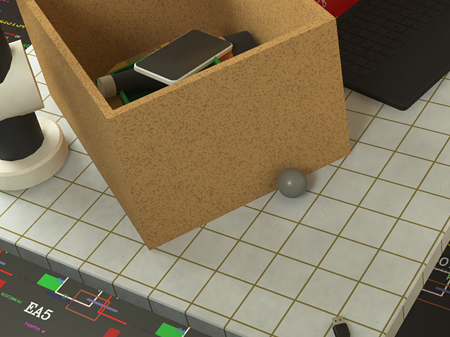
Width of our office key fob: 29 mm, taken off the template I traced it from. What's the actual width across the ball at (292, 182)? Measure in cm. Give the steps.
Distance ≈ 123.5 cm
Endpoints: (277, 182), (307, 182)
Apparent size = 307 - 277 = 30 px
Focal length ≈ 970 px
Actual size = distance × apparent size / focal length = 123.5 × 30 / 970 = 3.8 cm
